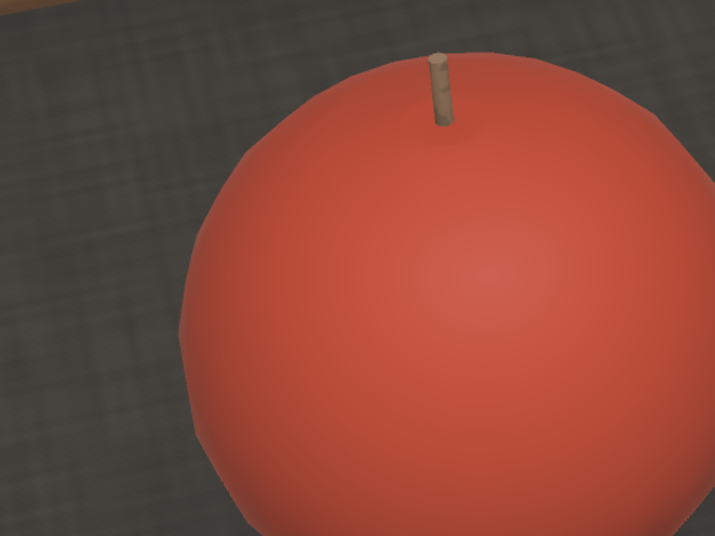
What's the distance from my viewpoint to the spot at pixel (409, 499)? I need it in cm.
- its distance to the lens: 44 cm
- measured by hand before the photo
44
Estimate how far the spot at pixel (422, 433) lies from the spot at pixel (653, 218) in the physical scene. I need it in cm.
4
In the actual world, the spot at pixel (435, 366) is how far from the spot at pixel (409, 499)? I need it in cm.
2
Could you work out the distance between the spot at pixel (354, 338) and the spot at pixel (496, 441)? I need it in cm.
2
